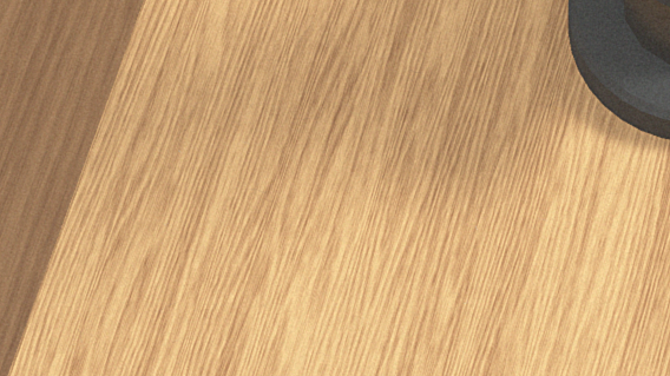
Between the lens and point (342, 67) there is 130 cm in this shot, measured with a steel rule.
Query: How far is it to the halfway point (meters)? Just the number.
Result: 0.65
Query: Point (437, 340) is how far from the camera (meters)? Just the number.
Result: 1.25
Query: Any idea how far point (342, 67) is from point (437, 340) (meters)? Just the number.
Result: 0.14
